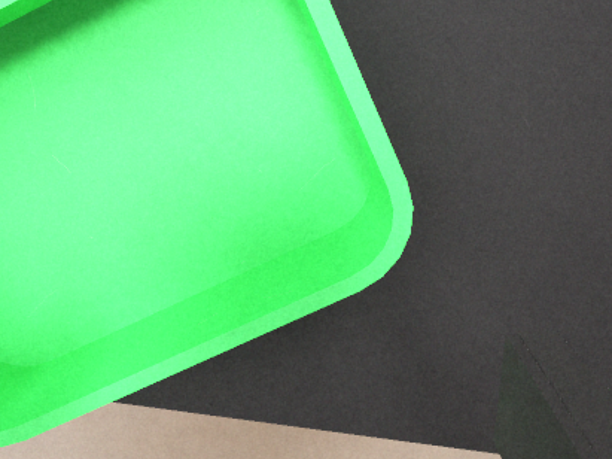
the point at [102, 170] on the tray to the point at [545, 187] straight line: 12.5 centimetres
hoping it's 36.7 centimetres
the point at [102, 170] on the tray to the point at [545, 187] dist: 12.5 centimetres
